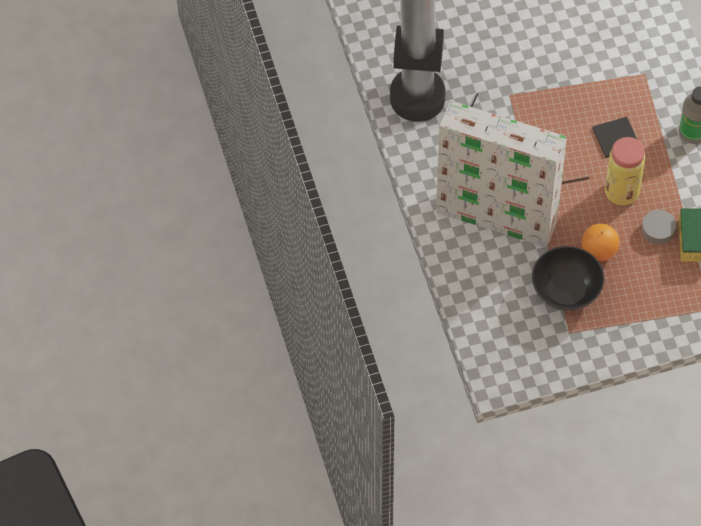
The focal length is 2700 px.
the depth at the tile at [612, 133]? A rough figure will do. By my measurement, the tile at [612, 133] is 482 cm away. 482 cm.
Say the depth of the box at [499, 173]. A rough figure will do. 456 cm.
